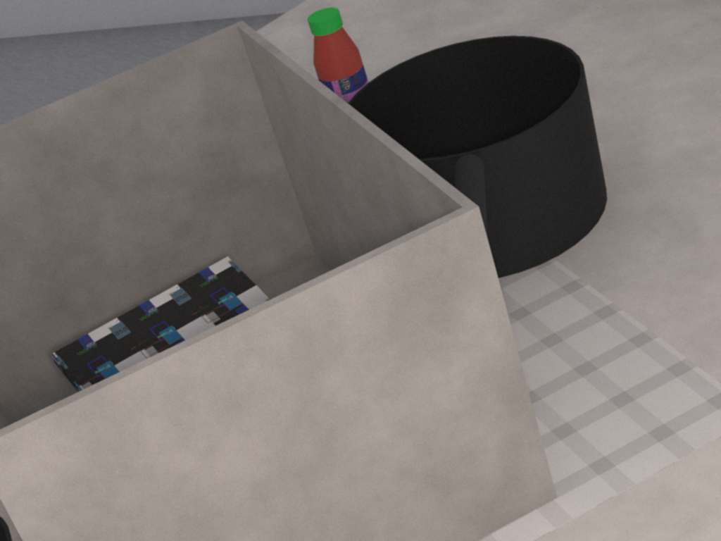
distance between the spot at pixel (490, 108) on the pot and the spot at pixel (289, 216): 21 cm
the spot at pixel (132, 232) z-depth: 119 cm
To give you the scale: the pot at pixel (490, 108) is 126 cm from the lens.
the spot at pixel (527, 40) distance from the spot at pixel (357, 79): 18 cm
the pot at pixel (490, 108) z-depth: 126 cm
